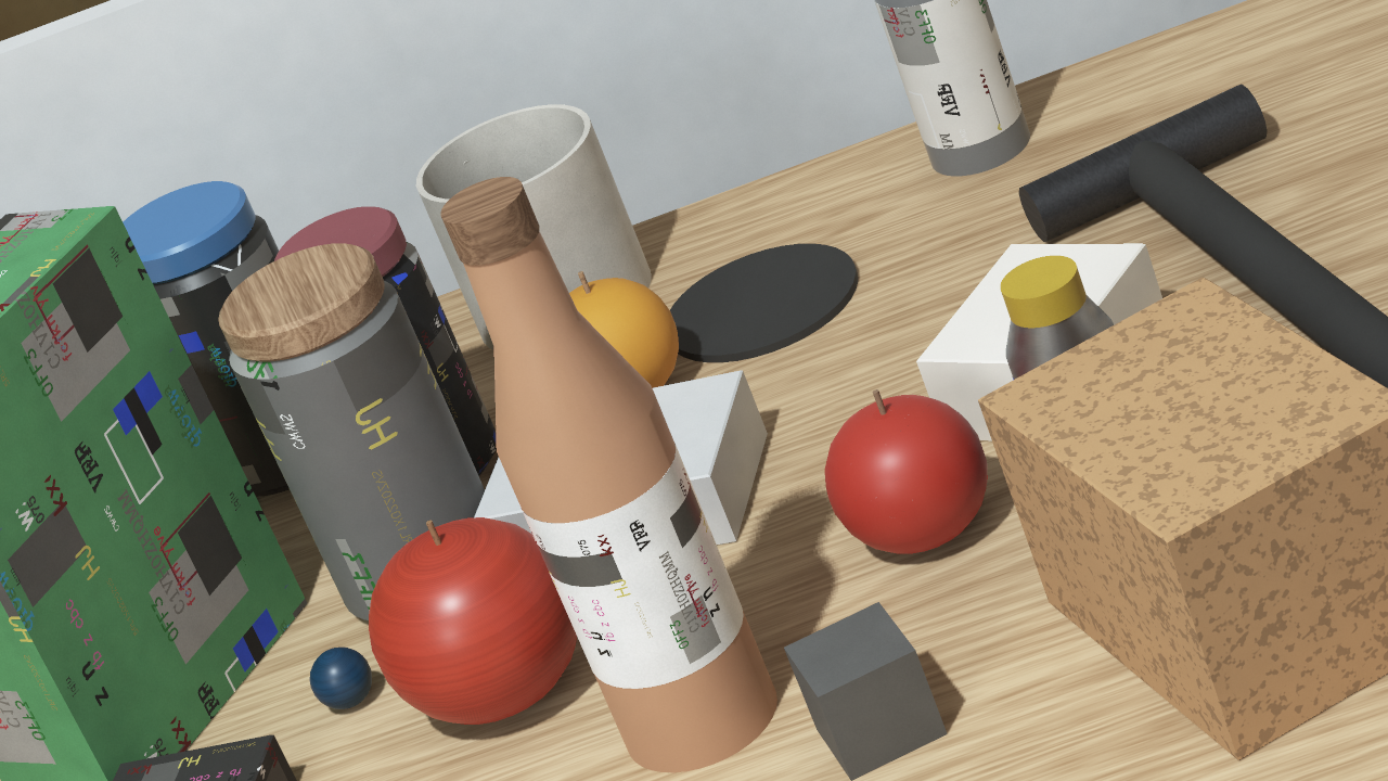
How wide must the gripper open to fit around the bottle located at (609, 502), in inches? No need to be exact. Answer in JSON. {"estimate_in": 2}
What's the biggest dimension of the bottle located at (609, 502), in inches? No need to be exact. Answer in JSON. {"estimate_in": 9}
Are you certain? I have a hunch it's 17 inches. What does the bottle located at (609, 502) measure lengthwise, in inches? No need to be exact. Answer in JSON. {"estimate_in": 9}
